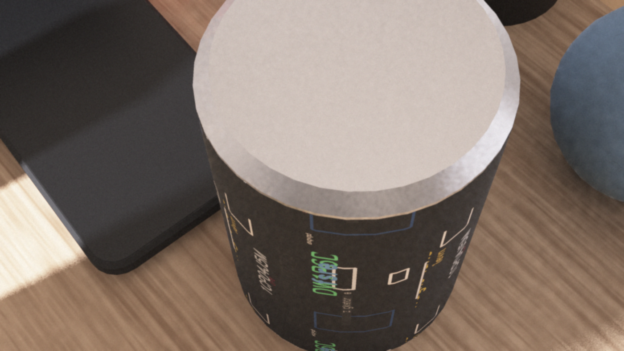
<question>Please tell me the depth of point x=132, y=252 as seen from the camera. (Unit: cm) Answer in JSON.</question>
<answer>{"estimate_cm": 27.6}</answer>
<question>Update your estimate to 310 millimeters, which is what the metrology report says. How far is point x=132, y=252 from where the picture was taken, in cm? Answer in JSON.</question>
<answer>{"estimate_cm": 31}</answer>
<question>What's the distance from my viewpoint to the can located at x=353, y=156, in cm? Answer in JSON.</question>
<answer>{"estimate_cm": 19.7}</answer>
